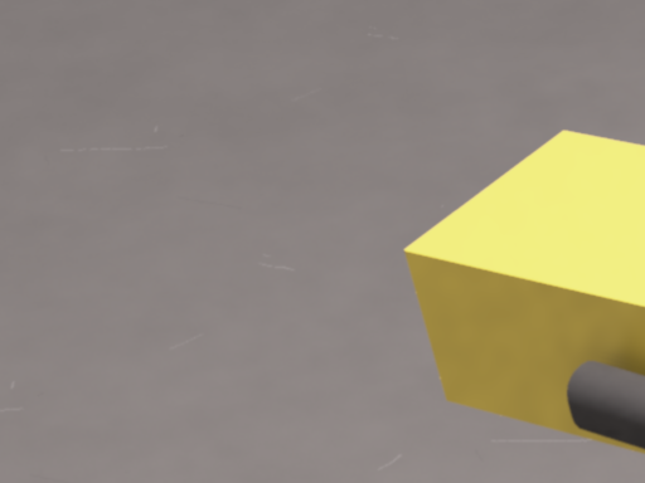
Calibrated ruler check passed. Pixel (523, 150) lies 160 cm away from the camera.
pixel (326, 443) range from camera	138.3 cm.
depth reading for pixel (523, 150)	160 cm.
